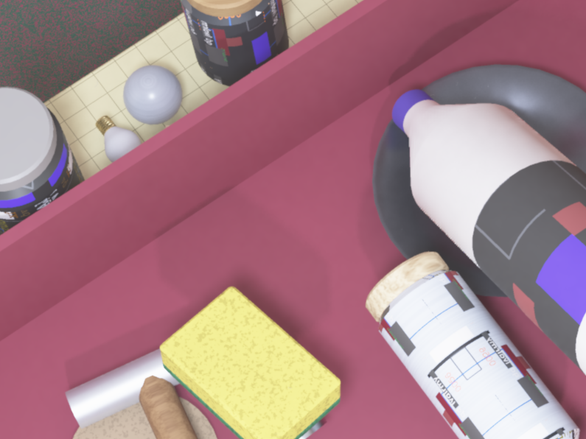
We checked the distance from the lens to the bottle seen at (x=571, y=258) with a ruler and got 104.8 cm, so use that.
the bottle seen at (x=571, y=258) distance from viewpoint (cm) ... 104.8
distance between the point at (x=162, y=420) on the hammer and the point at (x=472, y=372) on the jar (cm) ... 20.9
